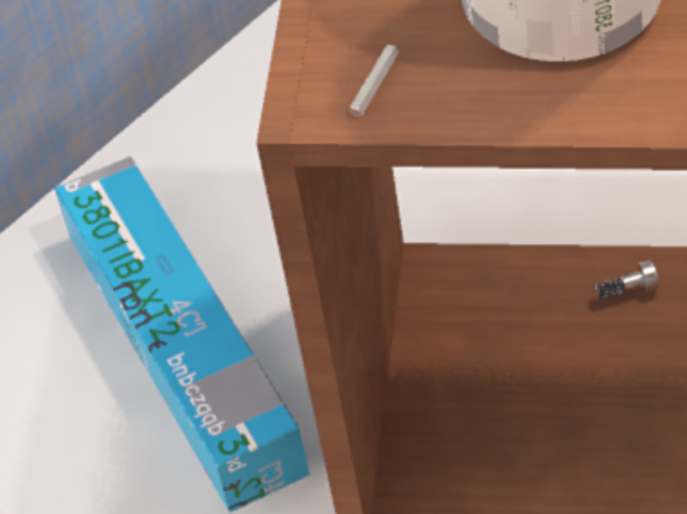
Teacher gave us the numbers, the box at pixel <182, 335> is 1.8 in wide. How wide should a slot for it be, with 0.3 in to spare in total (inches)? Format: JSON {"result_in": 2.1}
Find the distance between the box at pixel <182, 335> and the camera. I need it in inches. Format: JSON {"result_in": 43.1}
